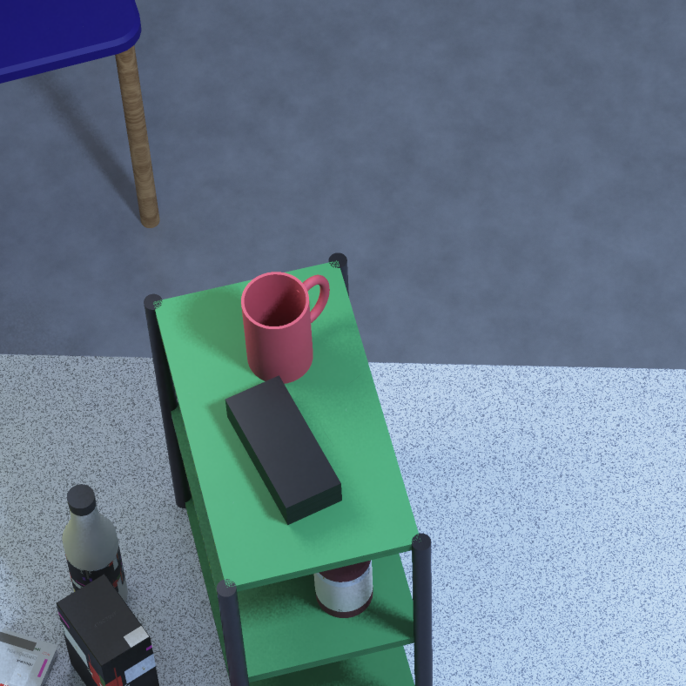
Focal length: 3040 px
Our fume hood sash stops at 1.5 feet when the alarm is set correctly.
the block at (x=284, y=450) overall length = 0.5 feet
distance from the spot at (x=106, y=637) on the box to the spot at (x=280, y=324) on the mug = 1.4 feet
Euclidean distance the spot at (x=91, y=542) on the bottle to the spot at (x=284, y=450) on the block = 1.3 feet
